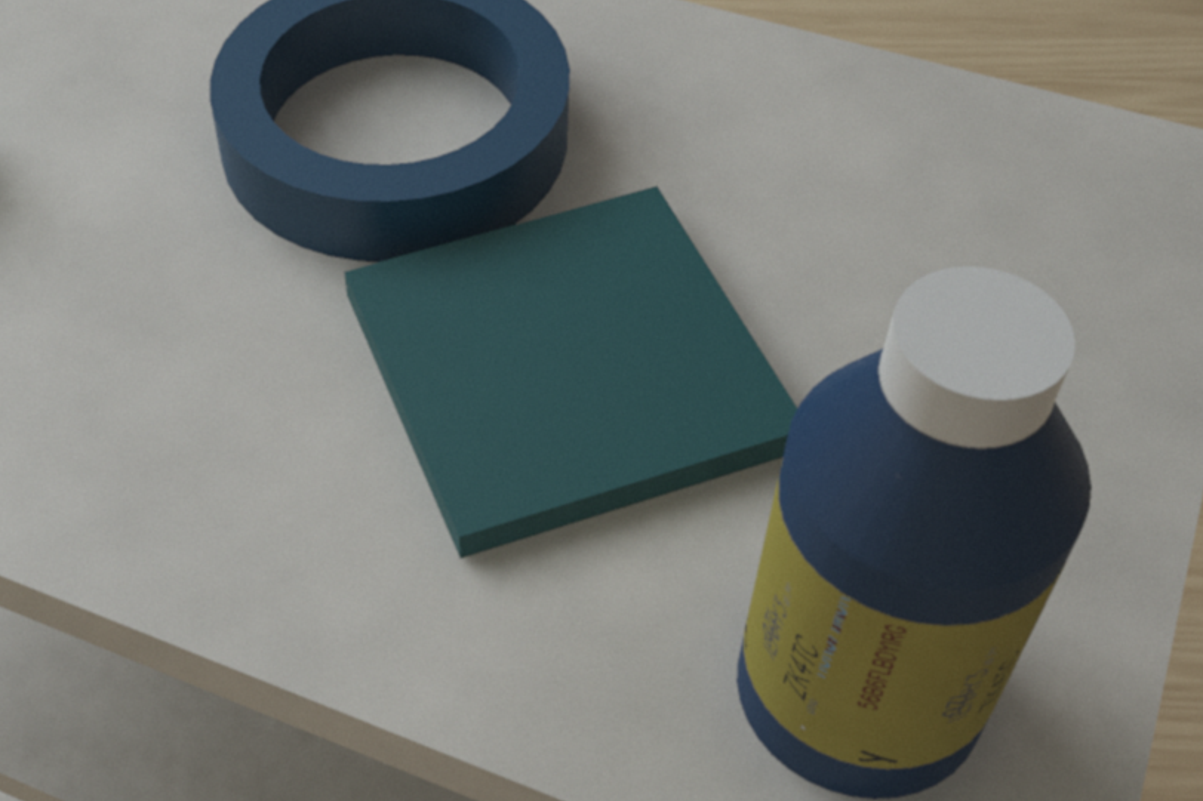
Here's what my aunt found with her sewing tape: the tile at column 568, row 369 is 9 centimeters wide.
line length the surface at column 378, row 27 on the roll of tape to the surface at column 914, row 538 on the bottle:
27 centimeters
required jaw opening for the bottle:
5 centimeters
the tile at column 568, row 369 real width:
9 centimeters
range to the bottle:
27 centimeters
